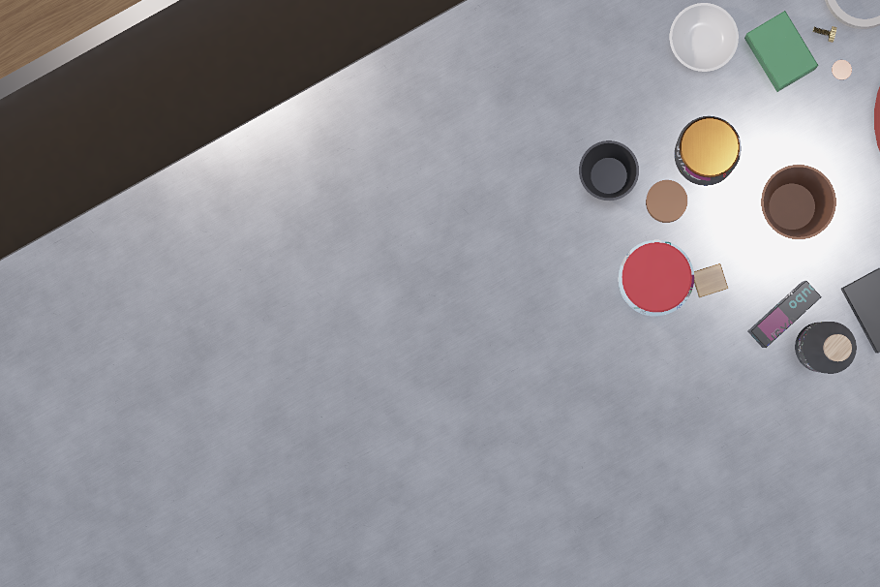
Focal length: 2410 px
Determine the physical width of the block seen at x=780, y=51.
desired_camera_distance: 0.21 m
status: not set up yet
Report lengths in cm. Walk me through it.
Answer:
Distance from the camera ≈ 287.4 cm
Endpoints: (760, 64), (802, 38)
Size in pixels = sqrt((802 - 760)^2 + (64 - 38)^2) = 49 px
True size = distance from the camera * size in pixels / focal length = 287.4 * 49 / 2410 = 5.8 cm
